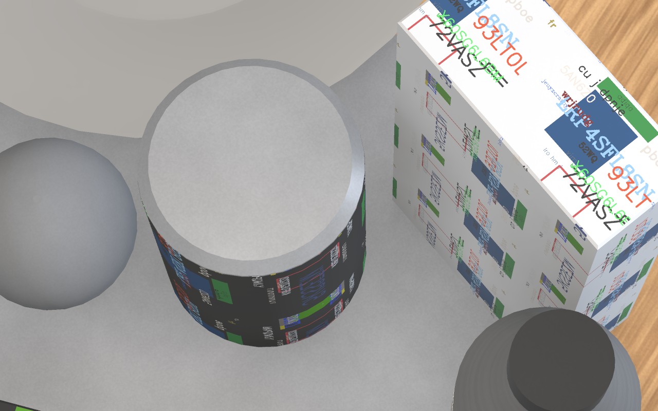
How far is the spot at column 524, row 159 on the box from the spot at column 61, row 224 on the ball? 194 millimetres
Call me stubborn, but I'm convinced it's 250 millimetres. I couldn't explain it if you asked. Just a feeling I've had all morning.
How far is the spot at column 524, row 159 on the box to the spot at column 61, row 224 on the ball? 194 millimetres
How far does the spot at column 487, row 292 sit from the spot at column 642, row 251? 106 millimetres
